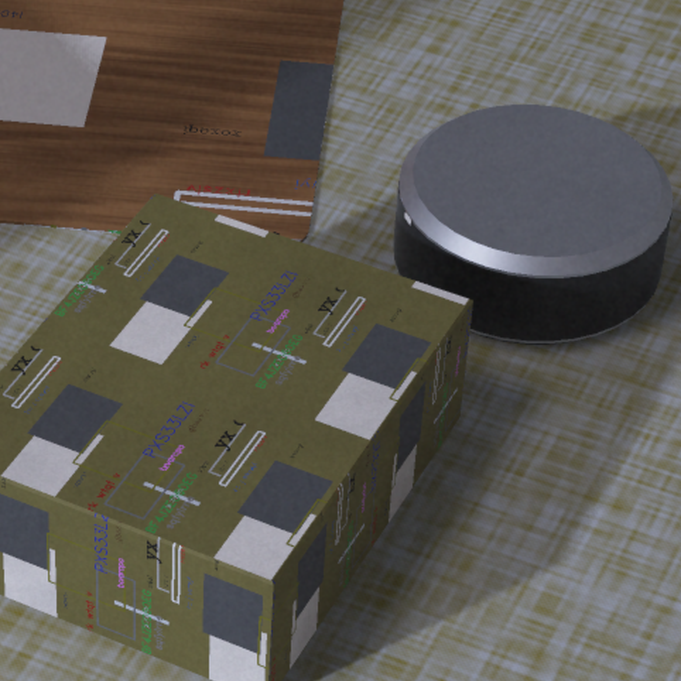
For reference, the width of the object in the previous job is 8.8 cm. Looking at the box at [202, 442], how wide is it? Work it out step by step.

Depth ~ 76.2 cm
Endpoints: (12, 357), (395, 511)
Size in pixels = sqrt((395 - 12)**2 + (511 - 357)**2) = 413 px
Focal length ~ 2690 px
True size = depth * size in pixels / focal length = 76.2 * 413 / 2690 = 11.7 cm
